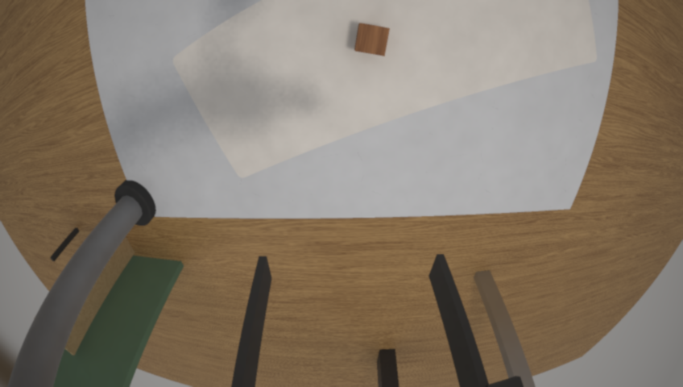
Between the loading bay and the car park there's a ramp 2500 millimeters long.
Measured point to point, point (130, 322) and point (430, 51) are 1701 millimeters apart.
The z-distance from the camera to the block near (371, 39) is 252 millimeters.
